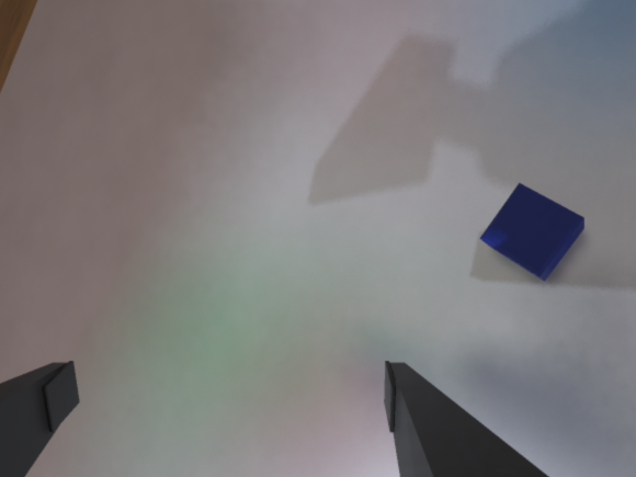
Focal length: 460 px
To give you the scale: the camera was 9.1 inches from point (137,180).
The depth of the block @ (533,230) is 4.7 inches.
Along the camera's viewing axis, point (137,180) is 9.1 inches out.
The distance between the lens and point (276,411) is 6.7 inches.
